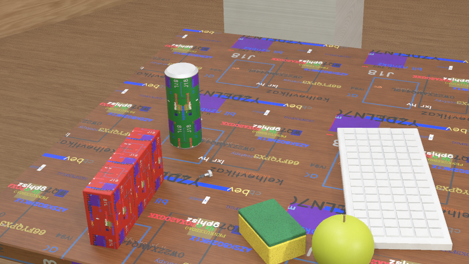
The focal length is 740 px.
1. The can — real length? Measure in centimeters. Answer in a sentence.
My estimate is 14 cm.
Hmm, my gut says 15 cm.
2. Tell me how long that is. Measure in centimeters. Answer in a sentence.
I'd put the can at 14 cm.
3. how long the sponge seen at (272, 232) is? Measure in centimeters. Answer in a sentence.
I'd say 9.2 cm.
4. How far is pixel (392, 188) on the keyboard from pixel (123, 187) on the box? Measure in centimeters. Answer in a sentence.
I'd say 38.1 cm.
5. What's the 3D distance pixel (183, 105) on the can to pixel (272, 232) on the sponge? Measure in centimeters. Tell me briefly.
30.1 cm
